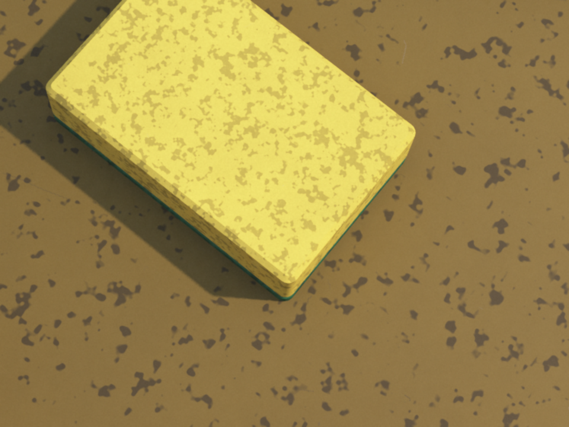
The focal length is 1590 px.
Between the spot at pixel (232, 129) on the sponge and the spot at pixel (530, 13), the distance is 5 in.
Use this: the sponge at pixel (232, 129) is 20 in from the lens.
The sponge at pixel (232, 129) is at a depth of 20 in.
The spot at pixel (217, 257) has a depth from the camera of 21 in.
